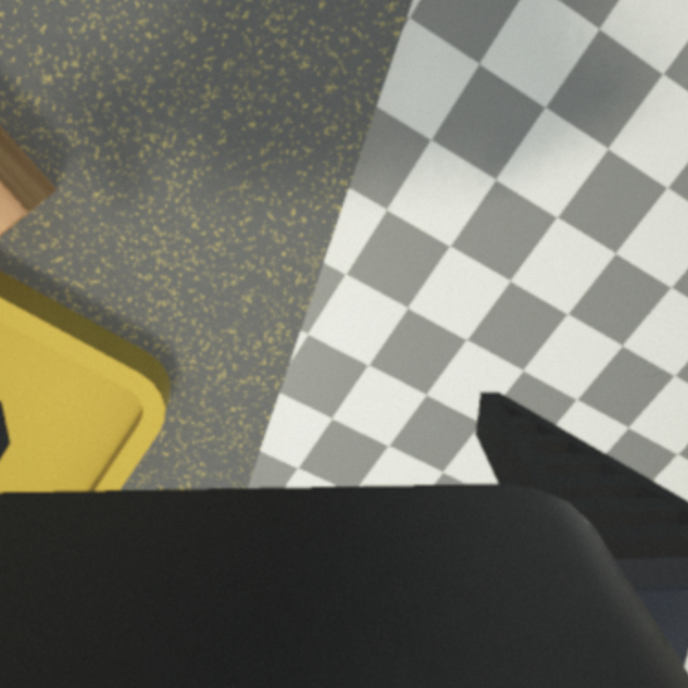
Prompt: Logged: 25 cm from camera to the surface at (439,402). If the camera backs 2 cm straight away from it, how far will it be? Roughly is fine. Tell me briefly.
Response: It works out to 27 cm.

